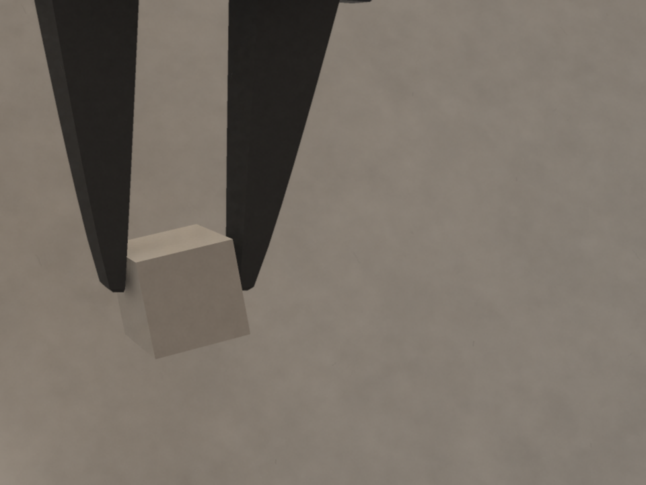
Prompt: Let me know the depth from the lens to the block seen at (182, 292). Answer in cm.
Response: ~33.4 cm

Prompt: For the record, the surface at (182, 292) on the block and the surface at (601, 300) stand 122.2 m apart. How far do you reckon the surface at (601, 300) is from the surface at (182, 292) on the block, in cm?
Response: 122.2 m can't be right. It looks like about 122.2 cm.

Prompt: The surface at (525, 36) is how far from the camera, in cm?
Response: ~170.3 cm

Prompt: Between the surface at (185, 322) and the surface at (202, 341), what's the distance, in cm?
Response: ~0.7 cm

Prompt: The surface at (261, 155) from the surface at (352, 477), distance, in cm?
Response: ~100.8 cm

